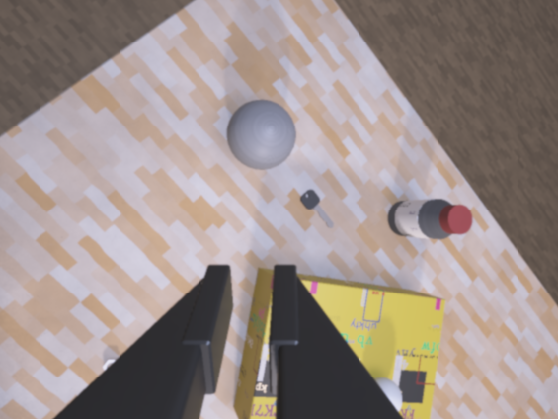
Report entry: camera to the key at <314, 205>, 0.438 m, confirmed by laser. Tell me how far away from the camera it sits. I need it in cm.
The camera depth at the key at <314, 205> is 43.8 centimeters.
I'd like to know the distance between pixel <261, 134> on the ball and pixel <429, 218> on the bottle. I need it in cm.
Going straight from pixel <261, 134> on the ball to pixel <429, 218> on the bottle covers 19.4 centimeters.
